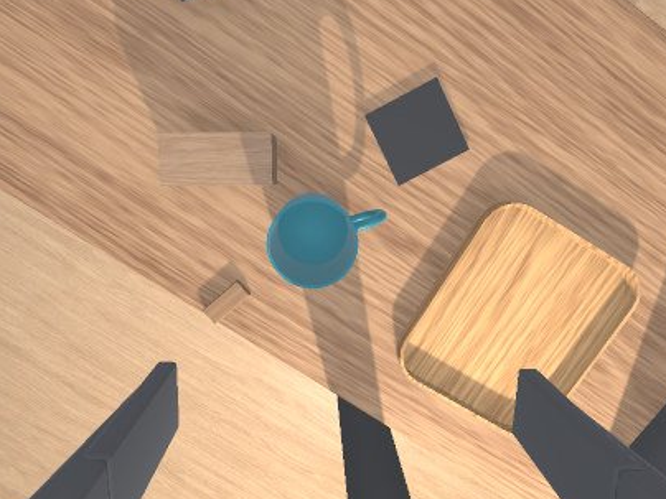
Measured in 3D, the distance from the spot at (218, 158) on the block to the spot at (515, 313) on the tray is 38.7 cm.
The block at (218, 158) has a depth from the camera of 44.5 cm.
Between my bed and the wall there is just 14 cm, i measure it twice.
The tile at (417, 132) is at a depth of 50.3 cm.
